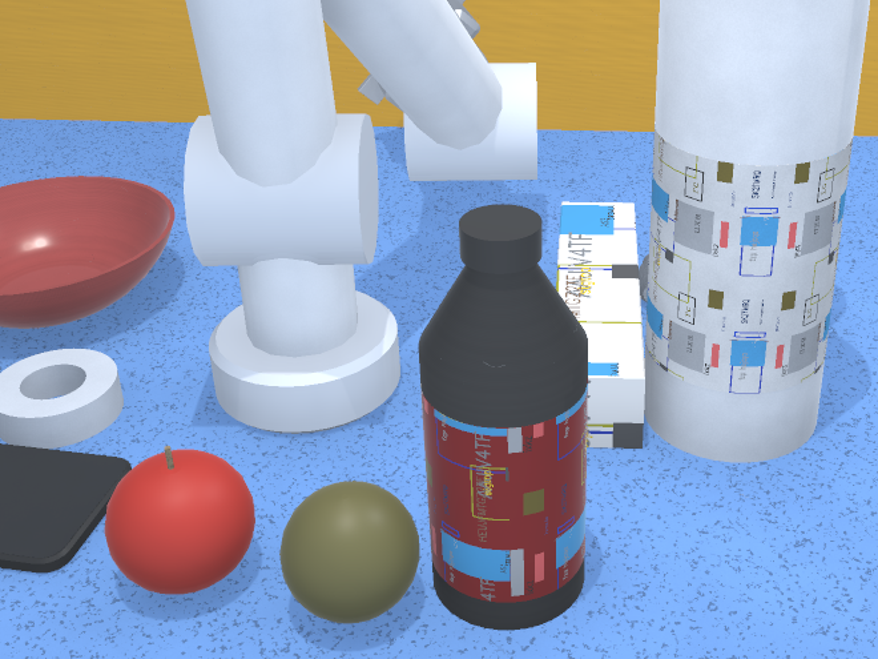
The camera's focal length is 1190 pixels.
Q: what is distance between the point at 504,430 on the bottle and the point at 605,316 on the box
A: 18.9 cm
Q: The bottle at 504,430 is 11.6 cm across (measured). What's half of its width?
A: 5.8 cm
